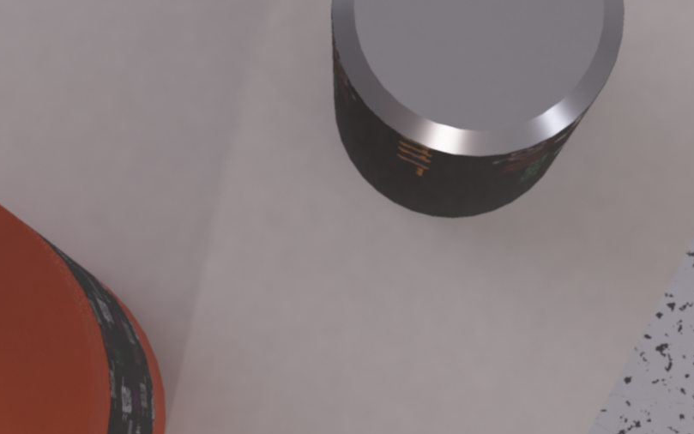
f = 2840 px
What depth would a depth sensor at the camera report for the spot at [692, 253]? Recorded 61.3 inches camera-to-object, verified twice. 61.3 inches.
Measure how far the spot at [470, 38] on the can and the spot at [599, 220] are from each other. About 7.2 inches.
